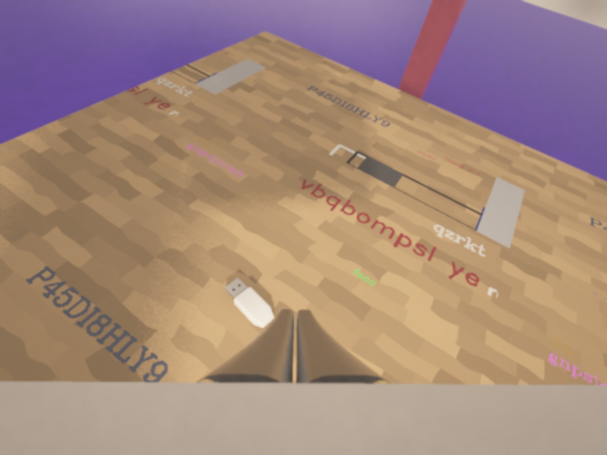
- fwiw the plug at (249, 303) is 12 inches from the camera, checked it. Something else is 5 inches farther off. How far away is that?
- 17 inches
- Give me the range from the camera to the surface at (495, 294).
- 14.4 inches
